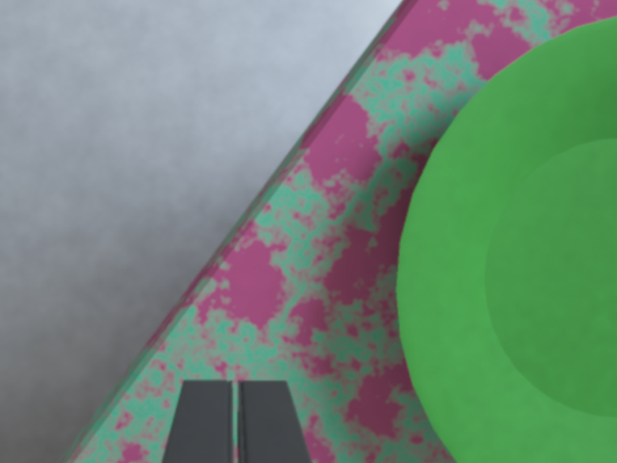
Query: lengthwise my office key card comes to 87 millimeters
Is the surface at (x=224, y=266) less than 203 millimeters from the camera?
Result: Yep.
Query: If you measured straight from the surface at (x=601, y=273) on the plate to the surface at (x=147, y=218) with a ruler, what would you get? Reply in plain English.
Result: As the crow flies, the surface at (x=601, y=273) on the plate to the surface at (x=147, y=218) is 696 millimeters.
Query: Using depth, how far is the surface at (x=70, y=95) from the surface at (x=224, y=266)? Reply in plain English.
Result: The surface at (x=70, y=95) and the surface at (x=224, y=266) are 716 millimeters apart.
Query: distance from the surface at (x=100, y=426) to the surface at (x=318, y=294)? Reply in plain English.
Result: A string stretched from the surface at (x=100, y=426) to the surface at (x=318, y=294) would measure 89 millimeters.
